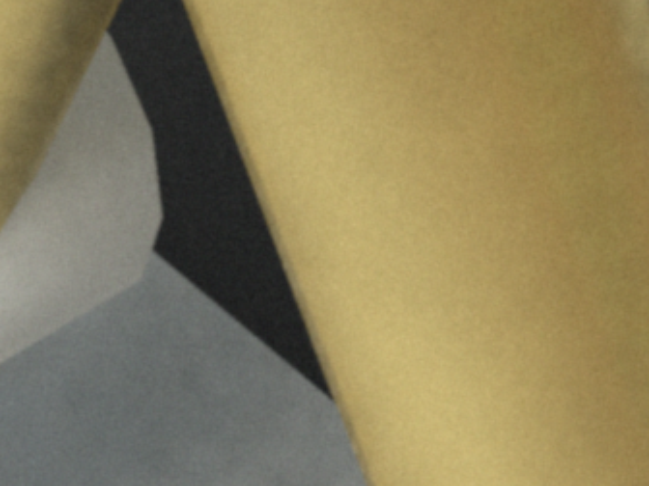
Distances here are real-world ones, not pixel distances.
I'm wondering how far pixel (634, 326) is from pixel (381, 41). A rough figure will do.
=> In the real scene, pixel (381, 41) and pixel (634, 326) are separated by 5 cm, point to point.
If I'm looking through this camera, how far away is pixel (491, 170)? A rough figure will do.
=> In camera coordinates, pixel (491, 170) has a depth of 39 cm.
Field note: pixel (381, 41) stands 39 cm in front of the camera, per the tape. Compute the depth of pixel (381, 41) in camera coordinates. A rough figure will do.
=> Along the camera's viewing axis, pixel (381, 41) is 39 cm out.
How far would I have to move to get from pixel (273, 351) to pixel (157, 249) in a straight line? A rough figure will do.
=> In the real scene, pixel (273, 351) and pixel (157, 249) are separated by 5 cm, point to point.
